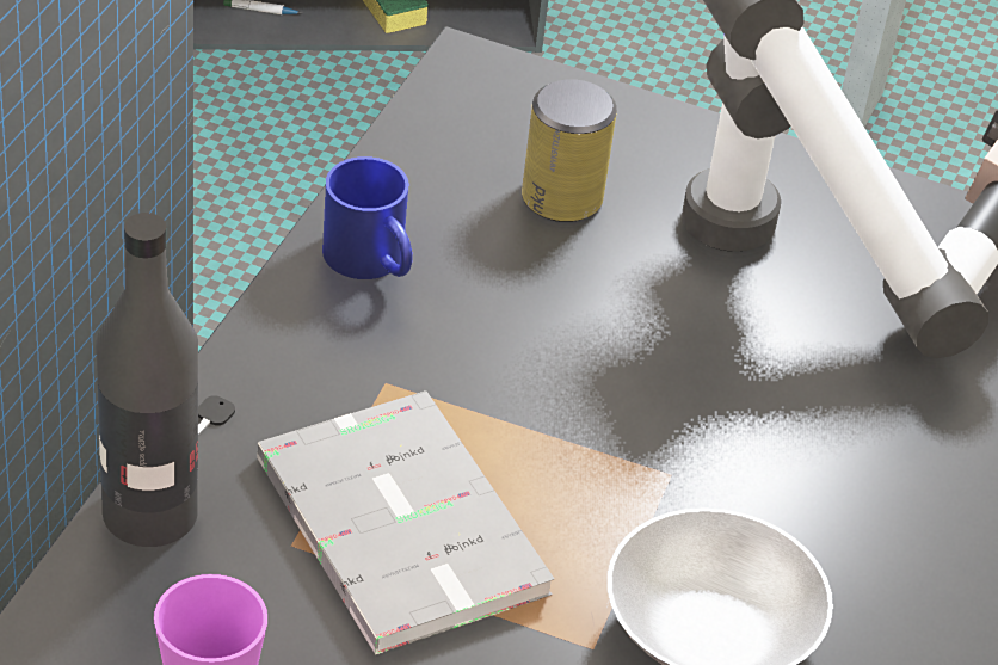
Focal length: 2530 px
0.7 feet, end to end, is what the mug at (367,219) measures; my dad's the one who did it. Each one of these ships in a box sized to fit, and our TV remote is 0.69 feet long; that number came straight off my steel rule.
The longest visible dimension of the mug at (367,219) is 0.7 feet.
